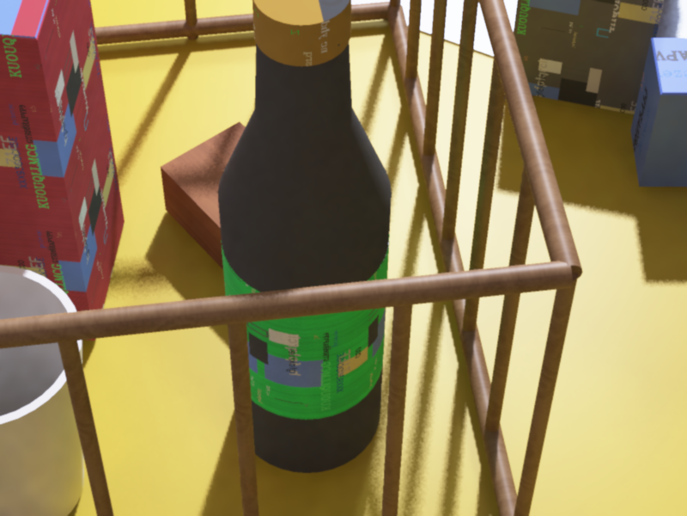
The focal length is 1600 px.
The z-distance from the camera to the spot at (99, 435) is 65.5 cm.
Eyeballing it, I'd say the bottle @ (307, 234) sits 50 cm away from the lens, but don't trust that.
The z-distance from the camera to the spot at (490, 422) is 64 cm.
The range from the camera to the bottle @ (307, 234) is 53 cm.
